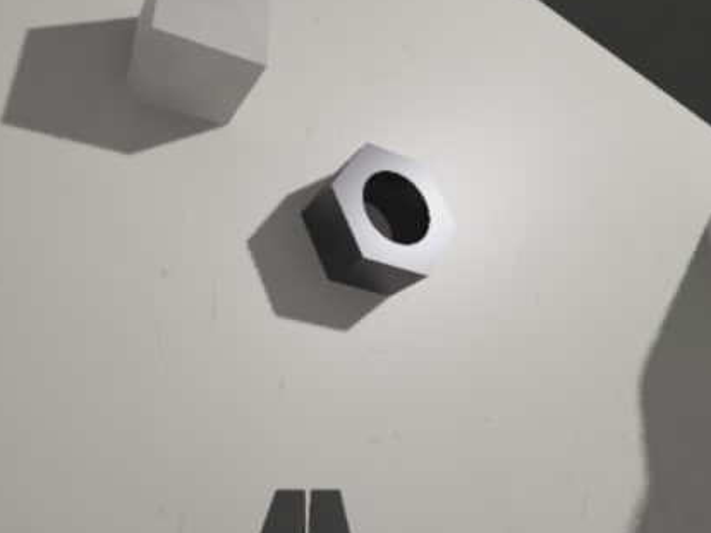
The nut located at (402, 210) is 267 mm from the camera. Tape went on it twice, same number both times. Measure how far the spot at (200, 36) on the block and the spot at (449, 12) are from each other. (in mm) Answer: 209
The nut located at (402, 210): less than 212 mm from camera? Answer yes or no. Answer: no
